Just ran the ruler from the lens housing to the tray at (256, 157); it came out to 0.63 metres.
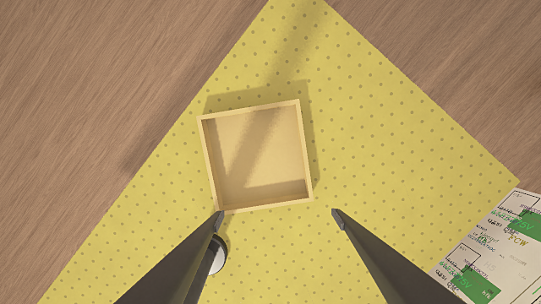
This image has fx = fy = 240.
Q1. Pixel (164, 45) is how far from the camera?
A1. 1.597 metres.

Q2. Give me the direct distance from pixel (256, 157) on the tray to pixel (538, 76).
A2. 2.179 metres.

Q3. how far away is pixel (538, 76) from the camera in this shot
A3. 1.614 metres.

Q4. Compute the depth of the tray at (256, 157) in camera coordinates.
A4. 0.63 metres.

